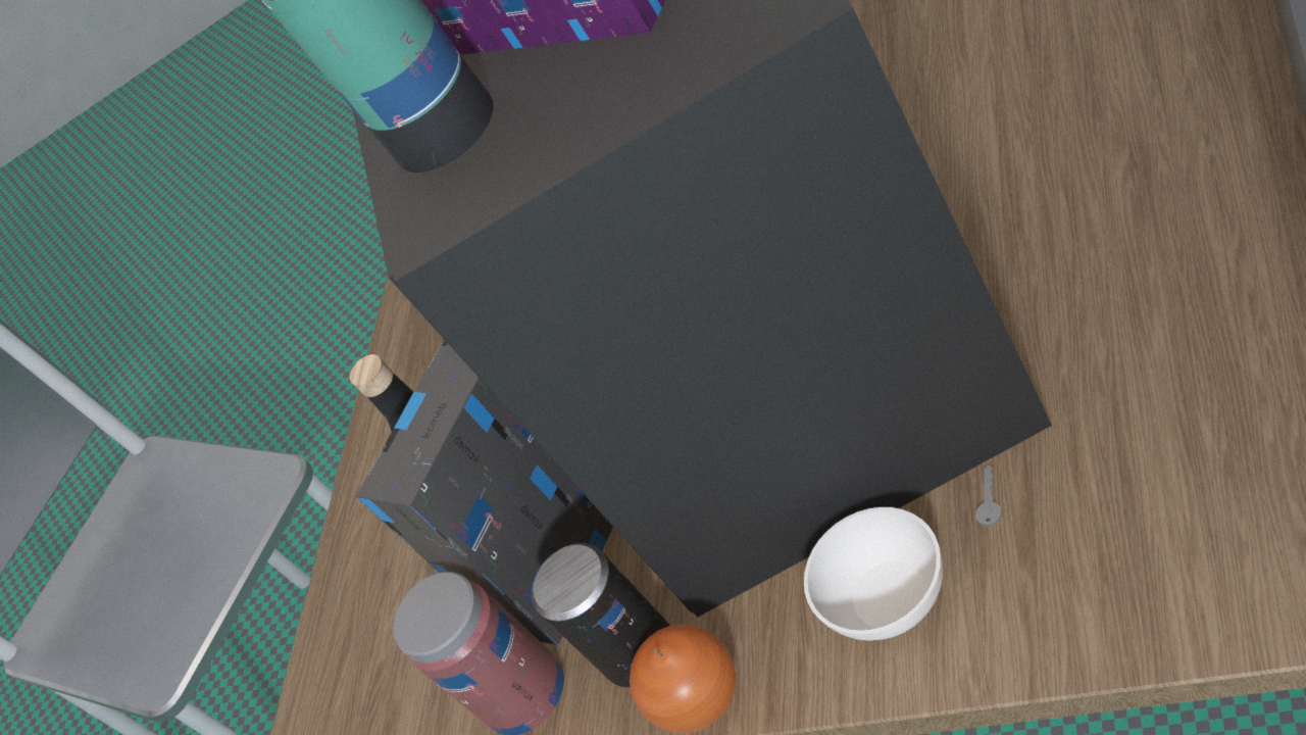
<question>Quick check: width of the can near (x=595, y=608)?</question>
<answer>2.5 inches</answer>
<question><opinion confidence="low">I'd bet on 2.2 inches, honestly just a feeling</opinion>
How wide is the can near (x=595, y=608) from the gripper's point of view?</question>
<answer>2.5 inches</answer>
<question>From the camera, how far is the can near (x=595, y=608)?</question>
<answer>44.8 inches</answer>
